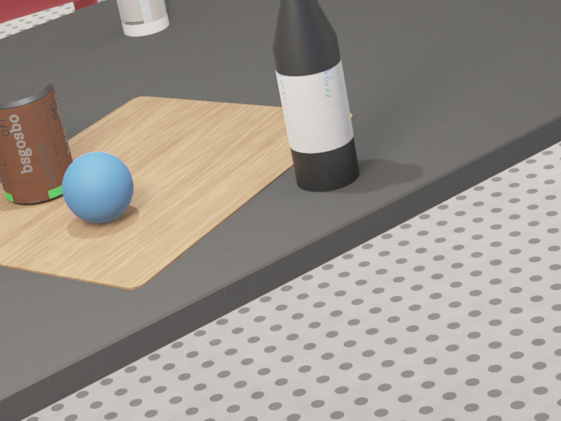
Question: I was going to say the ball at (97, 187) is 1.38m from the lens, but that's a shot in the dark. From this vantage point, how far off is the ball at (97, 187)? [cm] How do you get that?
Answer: True span ≈ 6.5 cm
Edge pixels: (62, 187), (133, 187)
Apparent span = 133 − 62 = 71 px
Focal length ≈ 1410 px
Distance from the camera = focal length × true span ÷ apparent span = 1410 × 6.5 ÷ 71 = 129.1 cm
